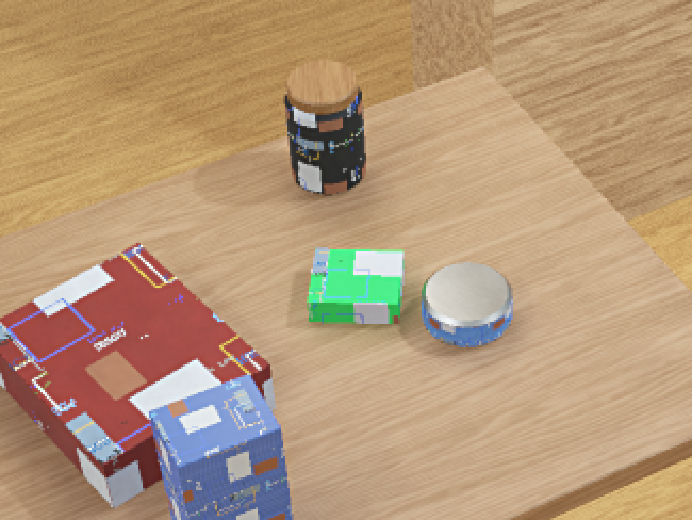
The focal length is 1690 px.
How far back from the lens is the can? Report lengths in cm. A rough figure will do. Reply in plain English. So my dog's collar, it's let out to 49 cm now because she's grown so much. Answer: It's about 157 cm away.
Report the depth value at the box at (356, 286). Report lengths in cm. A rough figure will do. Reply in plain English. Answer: It's roughly 160 cm from the lens.
